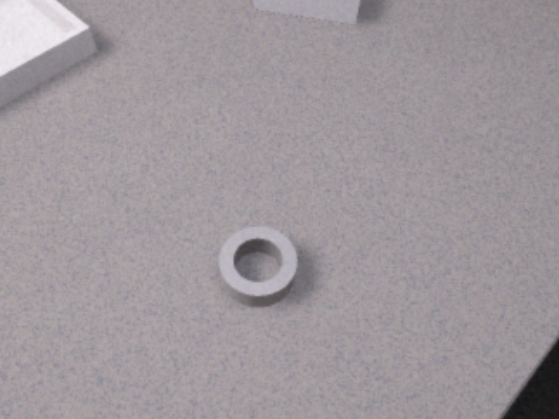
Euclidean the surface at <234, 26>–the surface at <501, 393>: 38 centimetres.
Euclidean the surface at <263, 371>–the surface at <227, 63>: 28 centimetres.
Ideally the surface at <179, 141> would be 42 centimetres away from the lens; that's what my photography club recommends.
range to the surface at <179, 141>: 39 centimetres.
